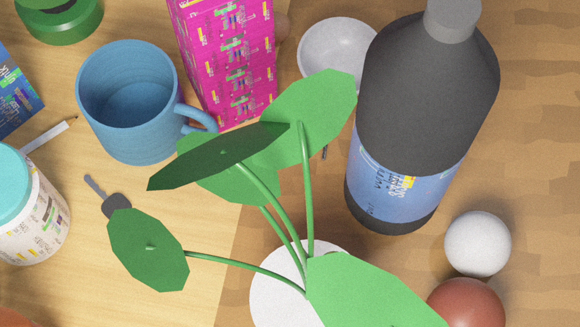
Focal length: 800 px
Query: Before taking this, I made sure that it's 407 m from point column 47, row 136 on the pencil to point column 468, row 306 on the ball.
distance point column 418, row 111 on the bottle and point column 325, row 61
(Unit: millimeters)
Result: 296 mm
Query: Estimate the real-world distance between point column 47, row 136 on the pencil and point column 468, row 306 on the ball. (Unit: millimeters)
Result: 407 m can't be right. It looks like about 407 mm.
